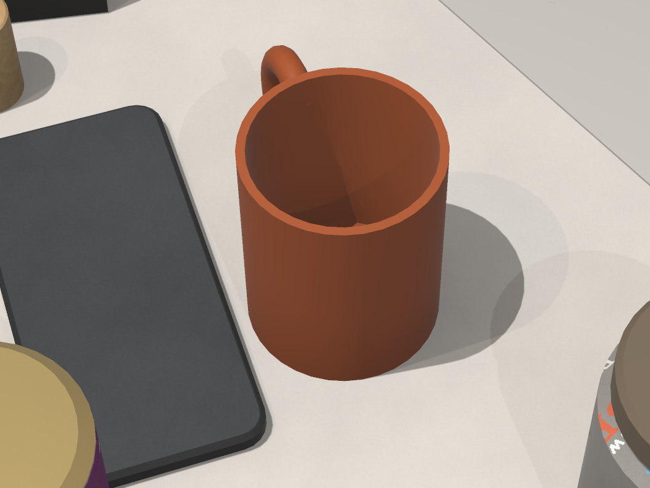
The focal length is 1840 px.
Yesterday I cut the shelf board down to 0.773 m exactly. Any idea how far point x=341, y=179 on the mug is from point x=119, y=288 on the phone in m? approximately 0.086 m
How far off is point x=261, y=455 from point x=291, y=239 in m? approximately 0.084 m
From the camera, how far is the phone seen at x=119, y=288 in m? approximately 0.637 m
